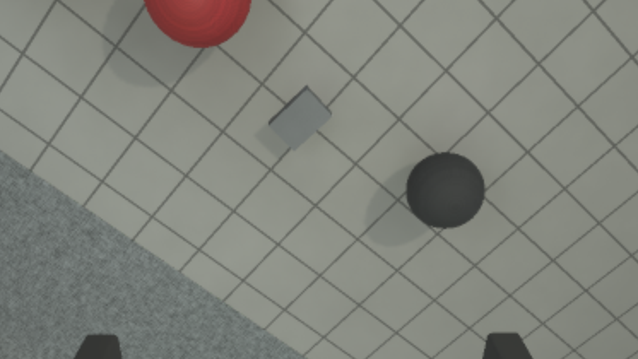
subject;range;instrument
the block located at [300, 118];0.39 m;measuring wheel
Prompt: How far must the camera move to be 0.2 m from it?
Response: That comes to 0.19 m.

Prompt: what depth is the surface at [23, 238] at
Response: The depth is 1.33 m.

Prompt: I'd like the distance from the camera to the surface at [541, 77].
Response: The depth is 0.4 m.

